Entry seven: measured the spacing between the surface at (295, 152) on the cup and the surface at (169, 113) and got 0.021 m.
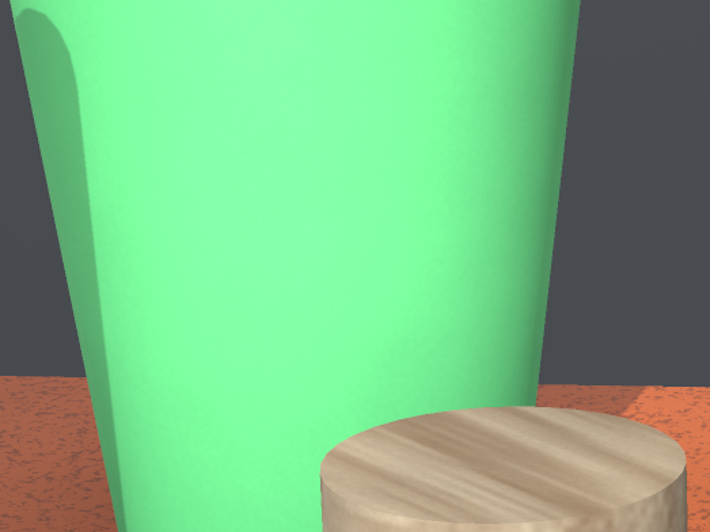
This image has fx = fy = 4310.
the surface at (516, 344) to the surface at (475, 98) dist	0.049 m.
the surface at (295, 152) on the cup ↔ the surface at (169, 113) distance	0.021 m.
